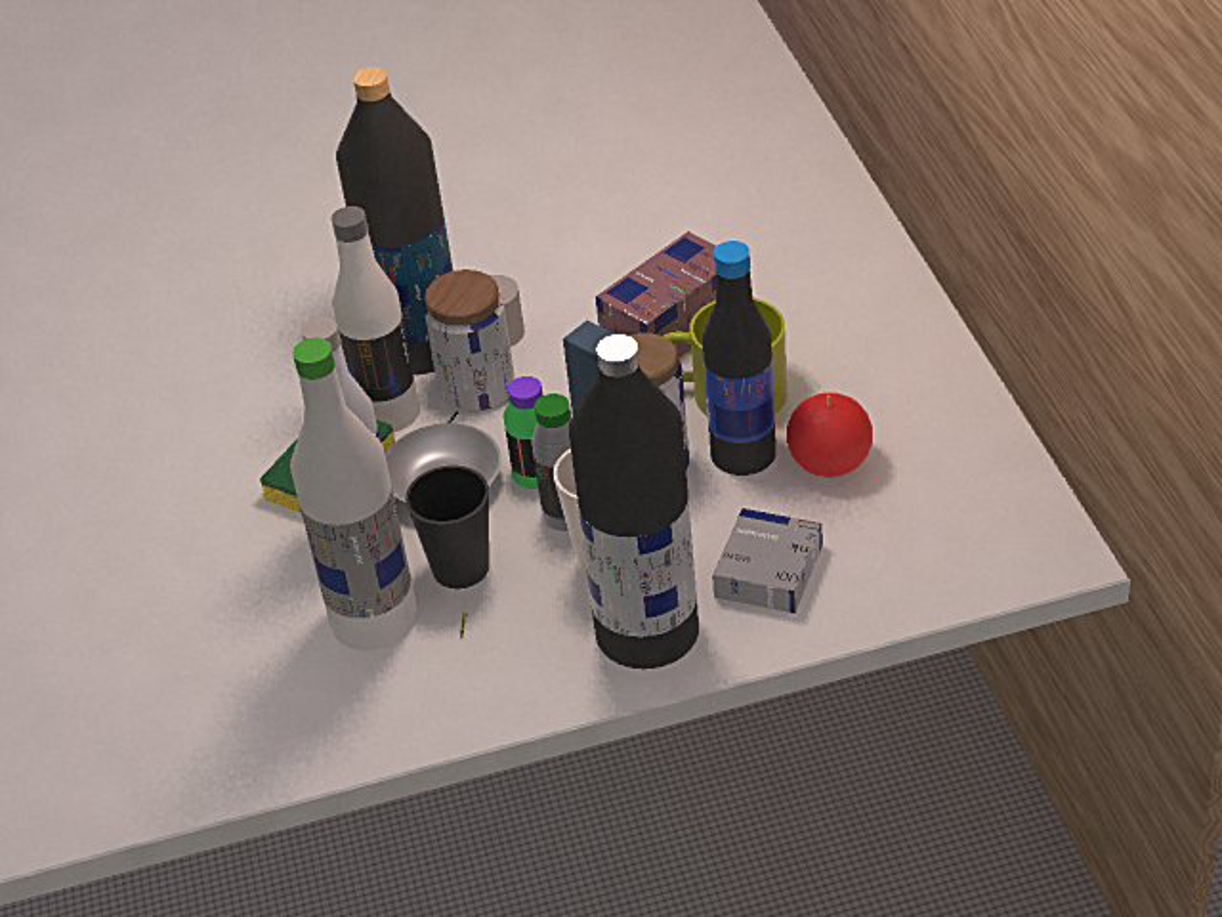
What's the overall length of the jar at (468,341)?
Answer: 0.13 metres
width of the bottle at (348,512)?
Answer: 0.07 metres
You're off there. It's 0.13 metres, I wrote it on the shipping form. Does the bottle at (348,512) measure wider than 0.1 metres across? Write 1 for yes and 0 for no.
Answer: 1
